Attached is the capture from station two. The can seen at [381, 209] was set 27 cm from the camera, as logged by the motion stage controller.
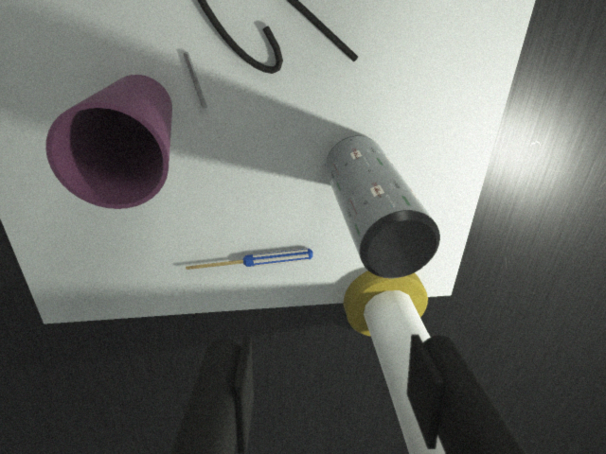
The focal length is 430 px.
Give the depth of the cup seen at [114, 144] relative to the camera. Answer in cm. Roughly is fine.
It's 31 cm away.

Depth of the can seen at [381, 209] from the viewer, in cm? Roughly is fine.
From what you told me, 27 cm.

